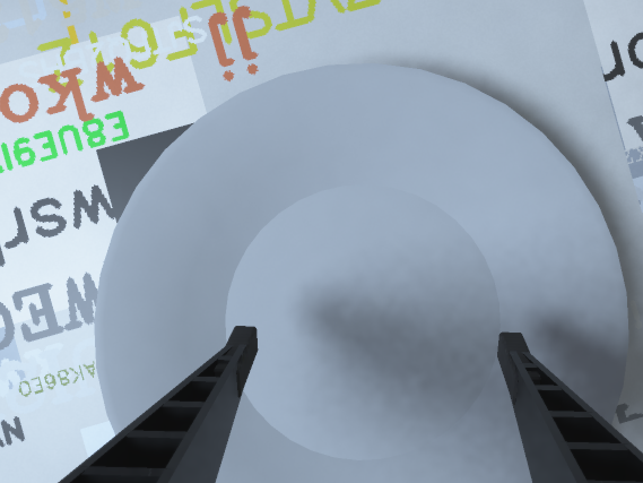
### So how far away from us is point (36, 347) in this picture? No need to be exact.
~0.22 m

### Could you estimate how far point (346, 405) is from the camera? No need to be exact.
~0.21 m

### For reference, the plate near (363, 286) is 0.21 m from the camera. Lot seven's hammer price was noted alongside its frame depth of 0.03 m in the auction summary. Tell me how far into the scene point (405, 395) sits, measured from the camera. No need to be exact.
~0.21 m

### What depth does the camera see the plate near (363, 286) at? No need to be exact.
0.21 m

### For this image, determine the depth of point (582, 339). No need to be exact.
~0.19 m

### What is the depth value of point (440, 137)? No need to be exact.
~0.2 m

